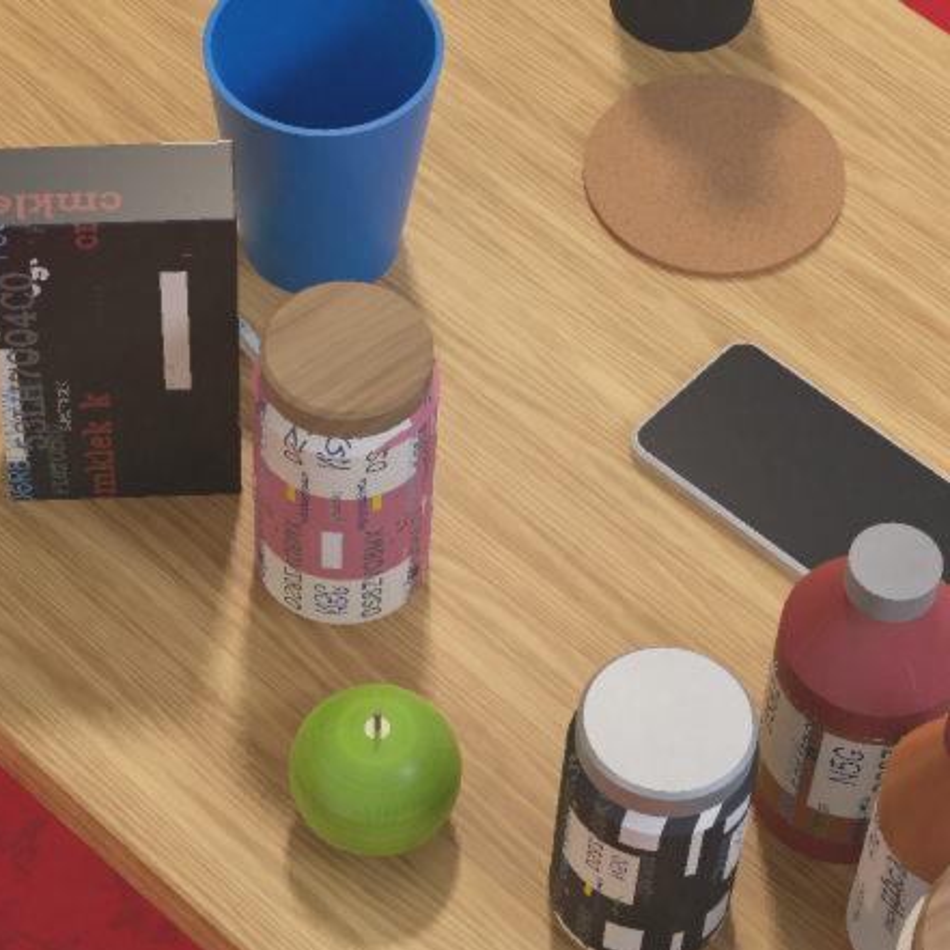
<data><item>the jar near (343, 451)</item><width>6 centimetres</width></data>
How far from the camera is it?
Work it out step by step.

Actual size: about 6.0 cm (from the question)
Endpoints: (253, 452), (434, 452)
Size in pixels = 434 - 253 = 181 px
Focal length: about 3480 px
Depth = focal length * actual size / size in pixels = 3480 * 6.0 / 181 = 115.4 cm
